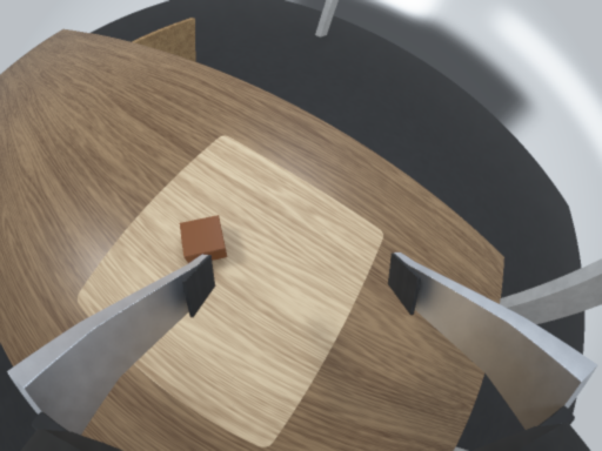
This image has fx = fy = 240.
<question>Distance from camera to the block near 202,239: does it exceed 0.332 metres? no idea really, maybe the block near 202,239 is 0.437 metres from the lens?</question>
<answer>no</answer>
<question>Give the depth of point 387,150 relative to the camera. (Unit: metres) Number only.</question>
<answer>1.636</answer>
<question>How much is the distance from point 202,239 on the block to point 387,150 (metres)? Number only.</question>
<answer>1.684</answer>
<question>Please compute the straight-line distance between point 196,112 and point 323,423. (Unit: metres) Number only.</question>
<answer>0.46</answer>
